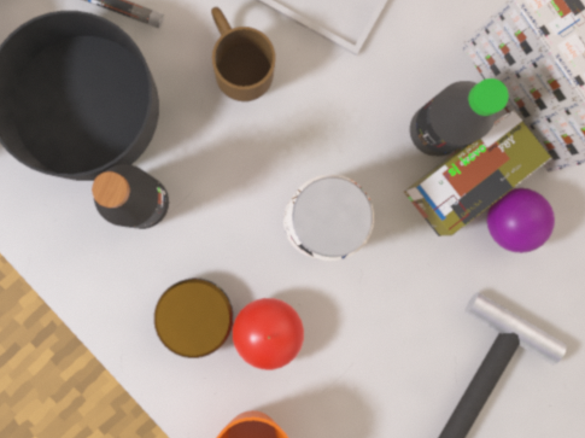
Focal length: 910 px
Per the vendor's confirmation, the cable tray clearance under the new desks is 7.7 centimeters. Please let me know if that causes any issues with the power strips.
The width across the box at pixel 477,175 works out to 6.4 centimeters.
